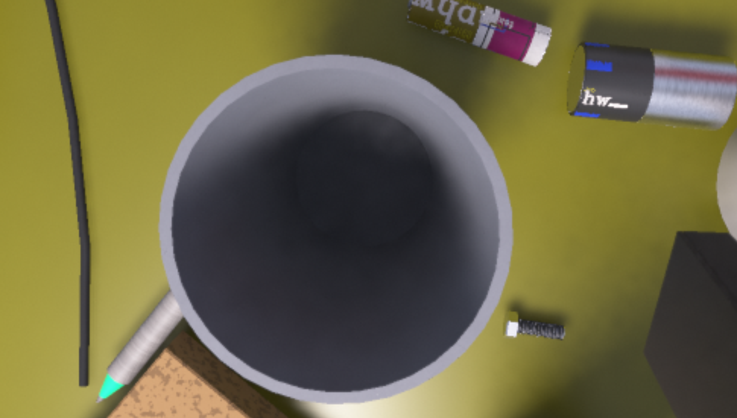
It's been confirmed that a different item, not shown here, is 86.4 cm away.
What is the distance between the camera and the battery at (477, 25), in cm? About 24.3 cm.
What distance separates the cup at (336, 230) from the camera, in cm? About 26.9 cm.
